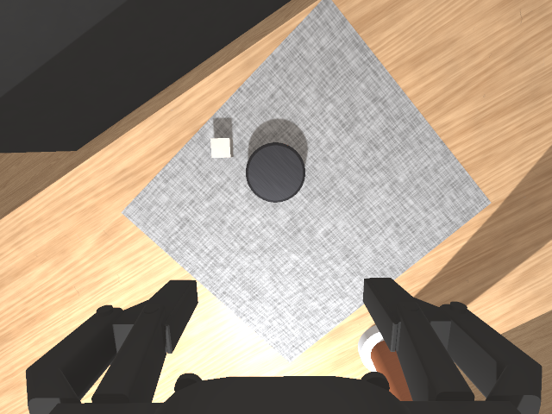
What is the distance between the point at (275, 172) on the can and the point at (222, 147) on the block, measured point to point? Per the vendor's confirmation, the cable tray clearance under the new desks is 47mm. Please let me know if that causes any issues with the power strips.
82mm
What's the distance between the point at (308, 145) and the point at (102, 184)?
323mm
